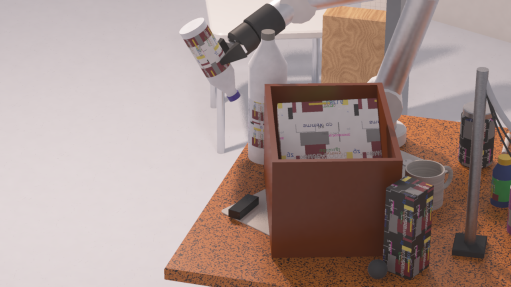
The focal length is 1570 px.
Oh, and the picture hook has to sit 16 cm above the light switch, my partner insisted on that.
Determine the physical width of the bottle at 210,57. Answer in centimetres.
6 cm
